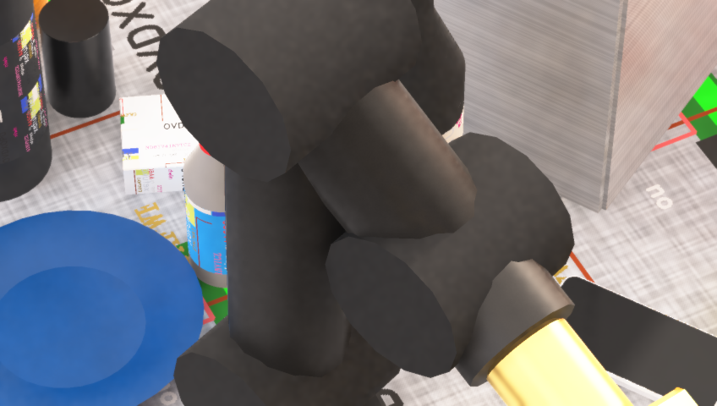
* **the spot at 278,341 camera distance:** 1.65 m.
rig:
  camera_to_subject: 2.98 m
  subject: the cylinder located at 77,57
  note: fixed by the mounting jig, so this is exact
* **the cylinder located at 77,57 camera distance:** 2.98 m.
